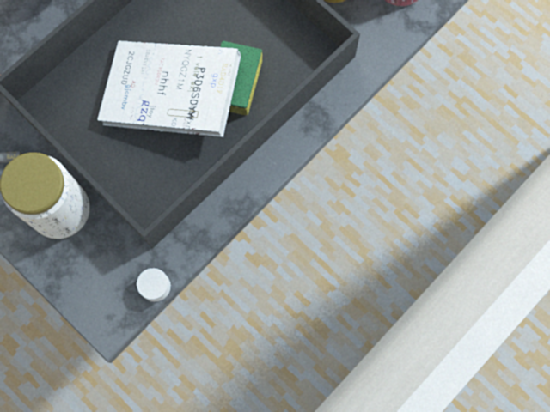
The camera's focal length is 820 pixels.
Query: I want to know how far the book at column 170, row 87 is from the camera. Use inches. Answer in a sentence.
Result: Its depth is about 44.4 inches.
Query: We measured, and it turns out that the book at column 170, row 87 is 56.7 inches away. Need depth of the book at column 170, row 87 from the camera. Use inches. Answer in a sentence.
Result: The camera is 56.7 inches from the book at column 170, row 87.
